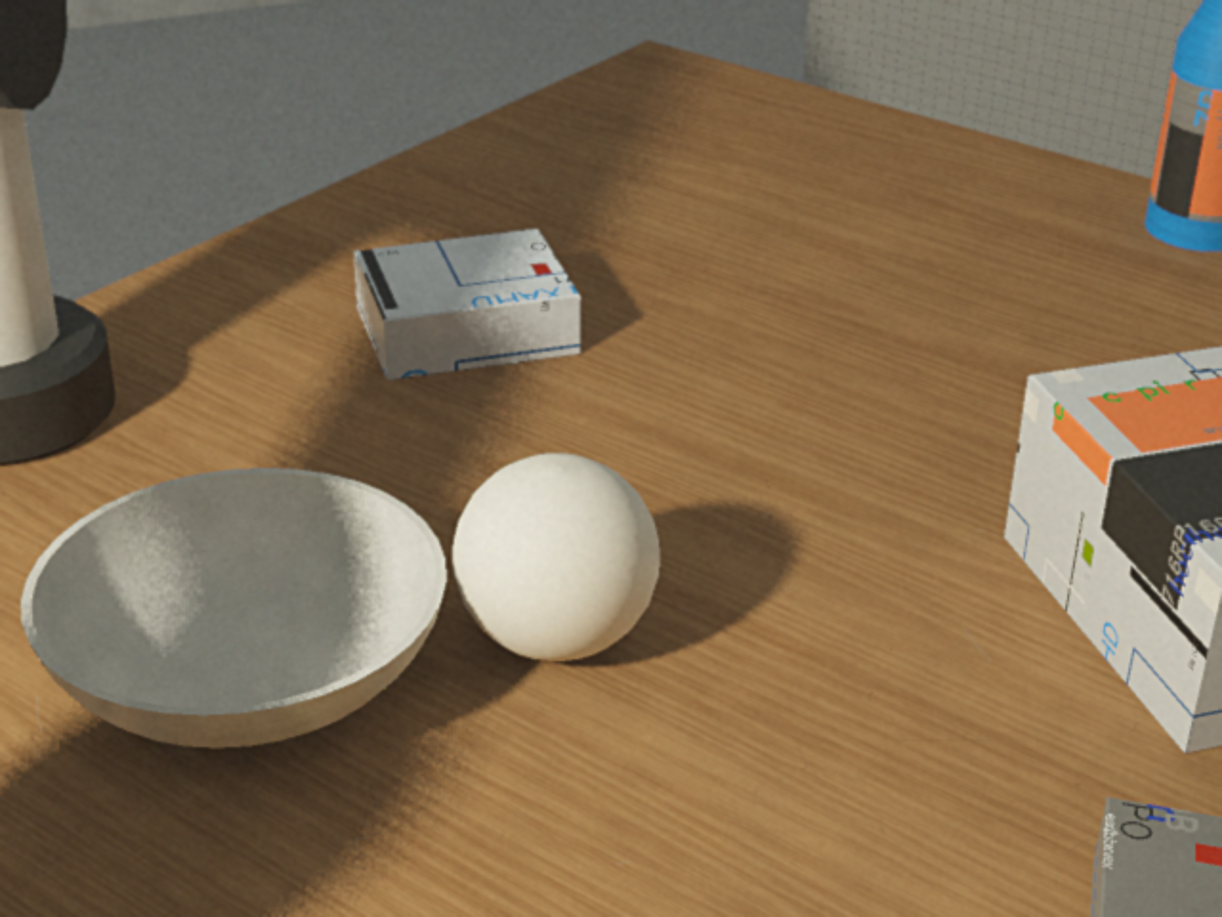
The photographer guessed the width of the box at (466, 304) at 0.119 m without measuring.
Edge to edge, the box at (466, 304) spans 0.09 m.
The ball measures 0.064 m across.
